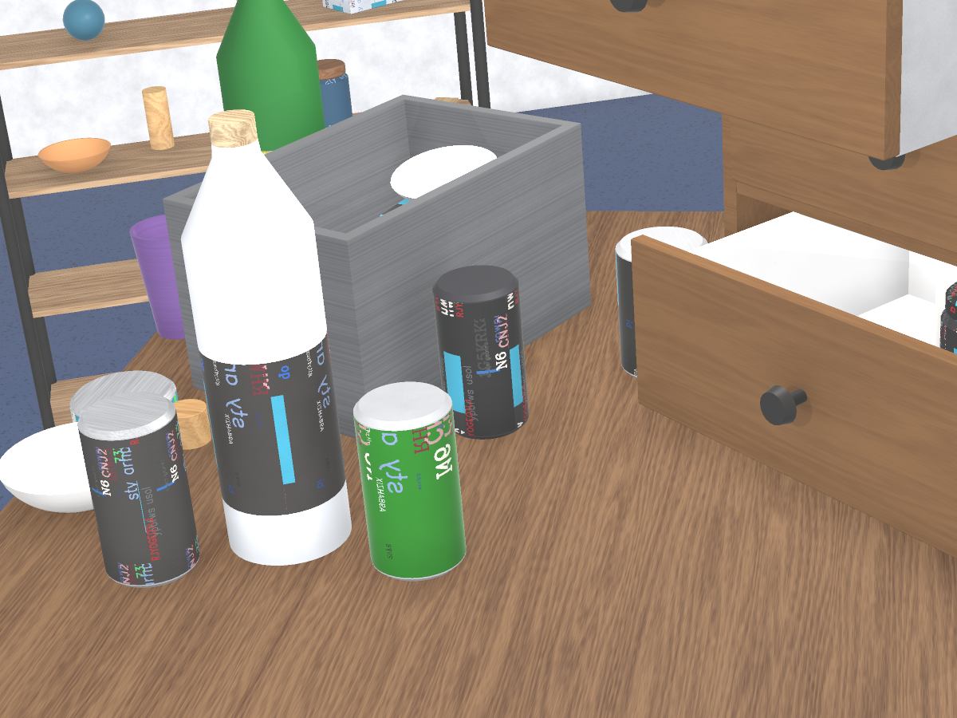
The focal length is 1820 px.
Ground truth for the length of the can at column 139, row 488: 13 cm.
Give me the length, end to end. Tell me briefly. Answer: 13 cm.
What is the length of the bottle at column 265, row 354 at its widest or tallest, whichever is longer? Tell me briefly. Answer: 31 cm end to end.
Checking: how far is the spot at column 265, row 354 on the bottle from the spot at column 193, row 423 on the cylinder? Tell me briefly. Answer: 24 cm
